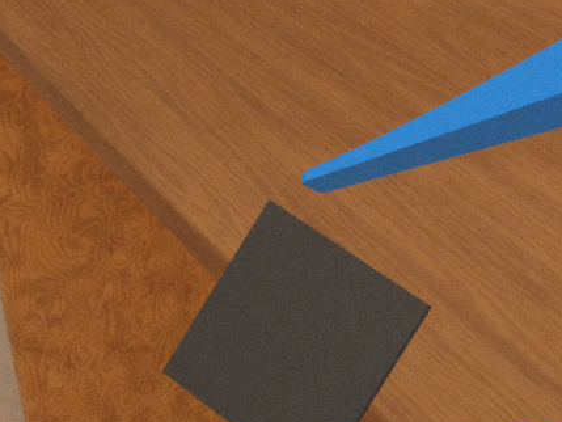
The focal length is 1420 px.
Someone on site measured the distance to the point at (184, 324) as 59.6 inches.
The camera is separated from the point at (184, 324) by 59.6 inches.
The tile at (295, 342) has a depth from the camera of 16 inches.
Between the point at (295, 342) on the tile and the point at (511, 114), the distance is 3.5 inches.
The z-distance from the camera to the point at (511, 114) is 15.2 inches.
